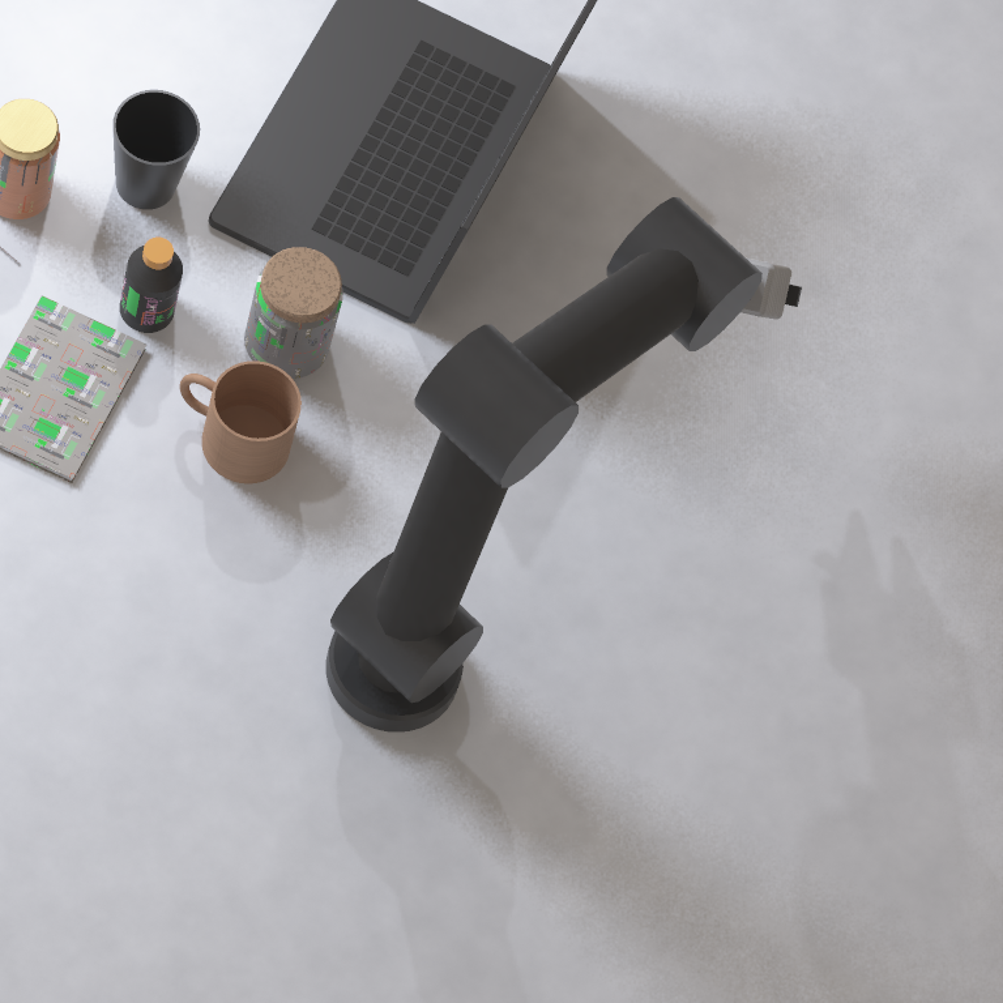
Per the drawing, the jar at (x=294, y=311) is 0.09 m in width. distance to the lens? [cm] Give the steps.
Real size = 9.0 cm (your figure)
Edge pixels: (253, 301), (336, 322)
Size in the image = √((336 - 253)² + (322 - 301)²) = 86 px
Focal length ≈ 5430 px
Distance = focal length · real size / size in the image = 5430 · 9.0 / 86 = 568.3 cm
